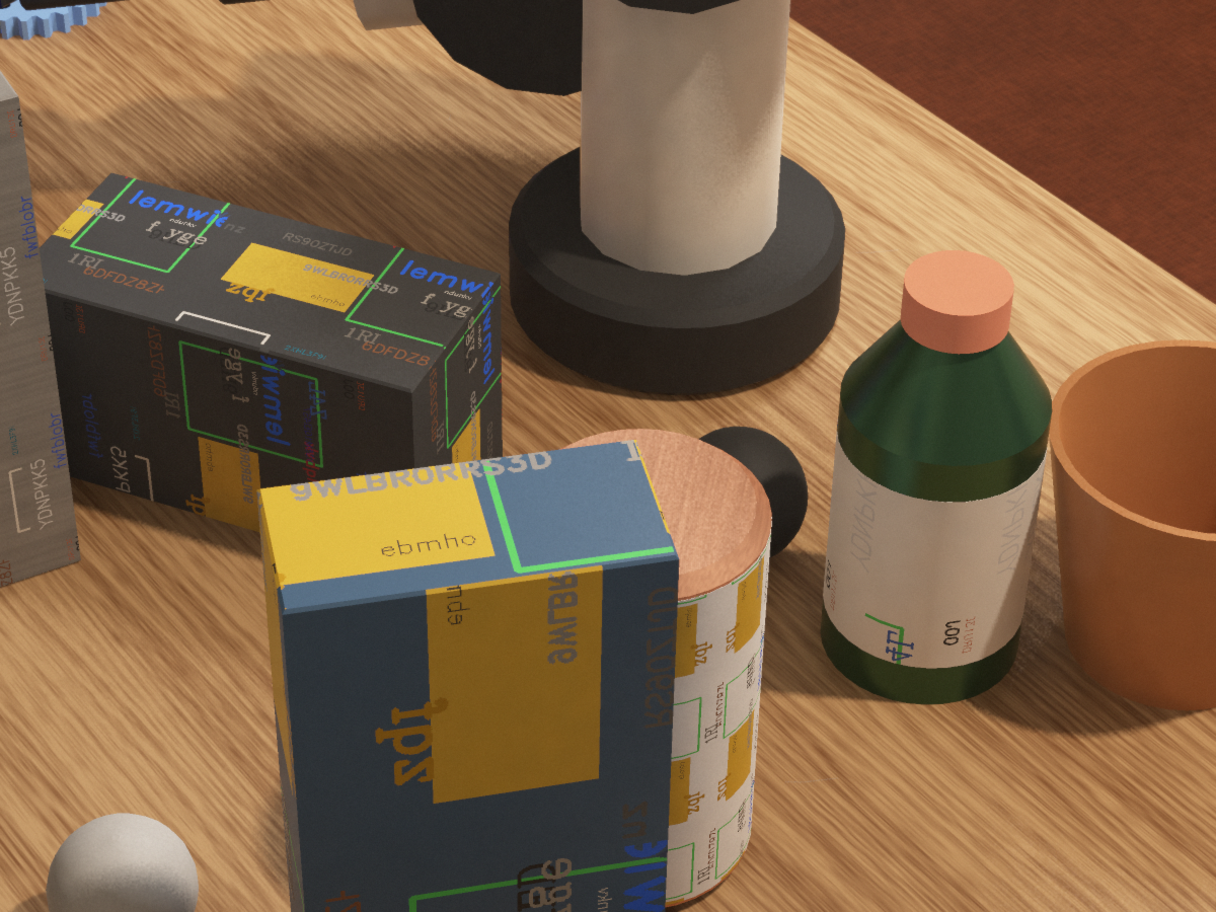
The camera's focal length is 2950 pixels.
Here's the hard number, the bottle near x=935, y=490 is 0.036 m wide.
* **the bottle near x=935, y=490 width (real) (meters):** 0.036
